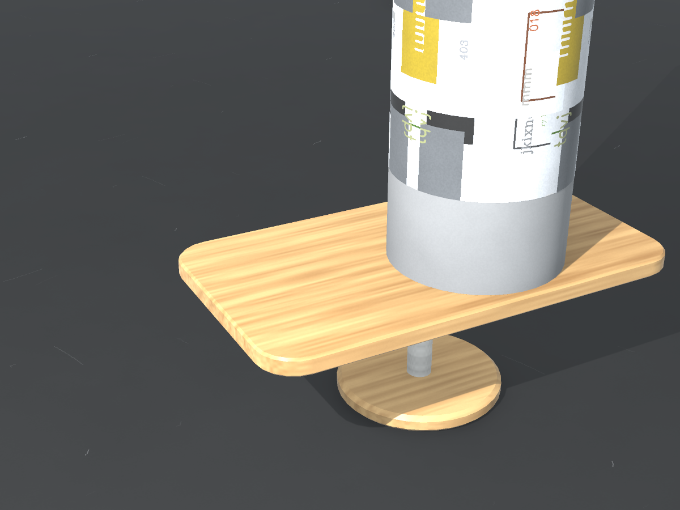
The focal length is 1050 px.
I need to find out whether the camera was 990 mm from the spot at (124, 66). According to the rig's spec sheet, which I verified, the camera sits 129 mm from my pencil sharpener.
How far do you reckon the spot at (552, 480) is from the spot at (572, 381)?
Straight-line distance, the spot at (552, 480) to the spot at (572, 381): 75 mm.
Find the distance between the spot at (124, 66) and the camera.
Seen from the camera, the spot at (124, 66) lies at a depth of 932 mm.
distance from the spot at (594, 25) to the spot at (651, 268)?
The direct distance between the spot at (594, 25) and the spot at (651, 268) works out to 680 mm.
